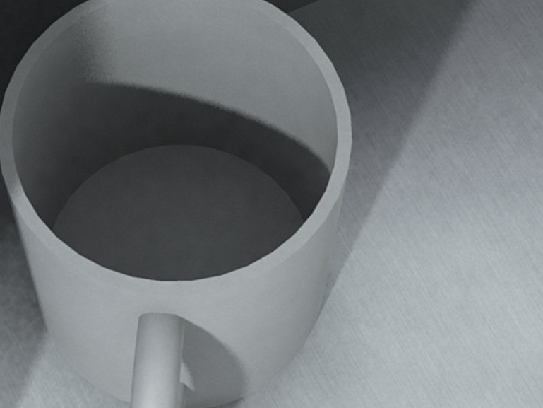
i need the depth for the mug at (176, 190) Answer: Approximately 41.1 centimetres.
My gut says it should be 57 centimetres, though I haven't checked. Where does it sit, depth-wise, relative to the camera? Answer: That's 41.1 centimetres.
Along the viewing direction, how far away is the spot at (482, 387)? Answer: The depth is 39.7 centimetres.
